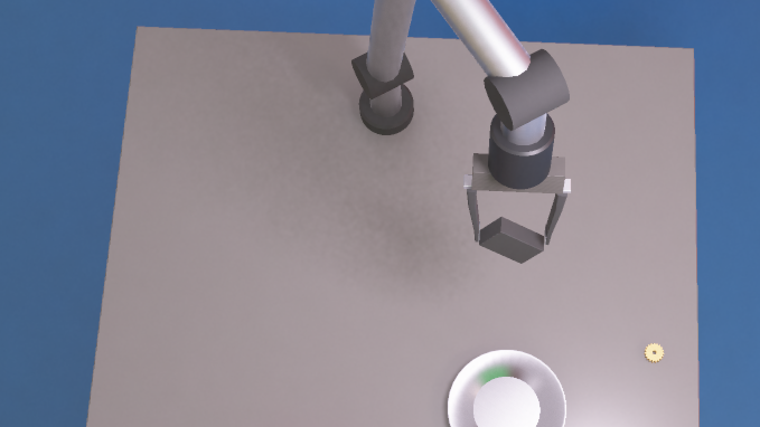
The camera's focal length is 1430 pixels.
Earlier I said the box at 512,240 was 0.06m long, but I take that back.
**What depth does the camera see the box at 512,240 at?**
1.79m

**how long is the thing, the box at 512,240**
0.08m

